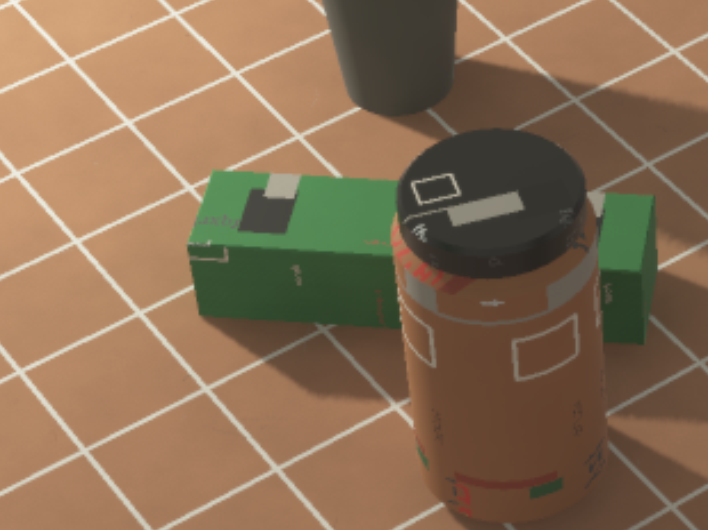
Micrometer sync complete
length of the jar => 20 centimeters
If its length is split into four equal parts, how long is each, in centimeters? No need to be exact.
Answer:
5
